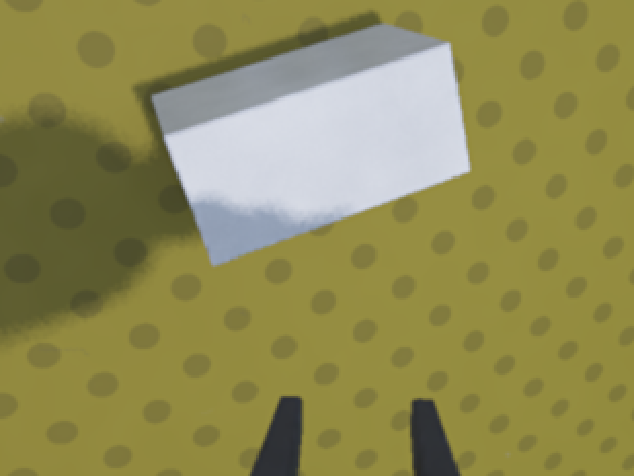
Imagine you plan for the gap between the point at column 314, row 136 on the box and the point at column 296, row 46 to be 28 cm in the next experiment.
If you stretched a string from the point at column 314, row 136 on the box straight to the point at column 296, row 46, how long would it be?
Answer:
6.3 cm
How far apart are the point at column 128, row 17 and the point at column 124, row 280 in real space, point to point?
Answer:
10.4 cm
